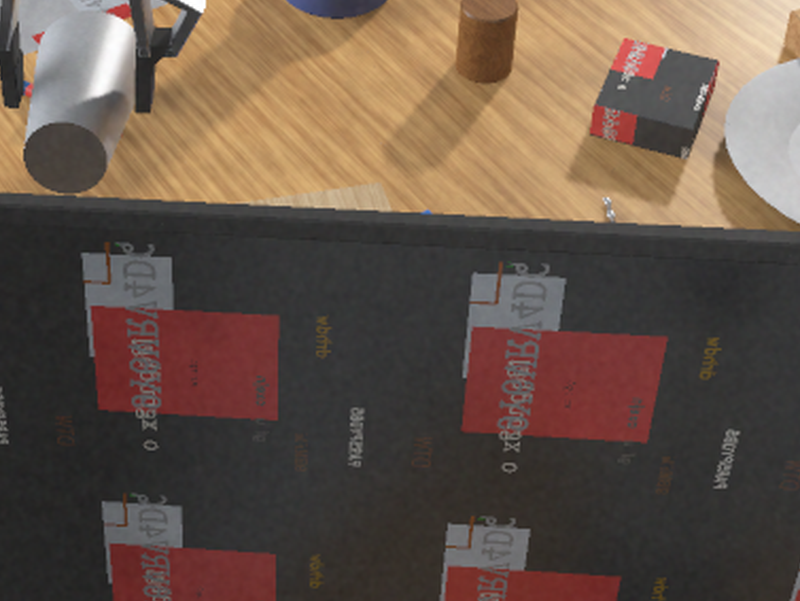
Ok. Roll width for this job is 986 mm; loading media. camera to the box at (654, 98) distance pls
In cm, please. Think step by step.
Real size ≈ 7.3 cm
Opposite edges: (603, 85), (706, 110)
Size in pixels = sqrt((706 - 603)^2 + (110 - 85)^2) = 106 px
Focal length ≈ 1890 px
Distance = focal length * real size / size in pixels = 1890 * 7.3 / 106 = 130.2 cm
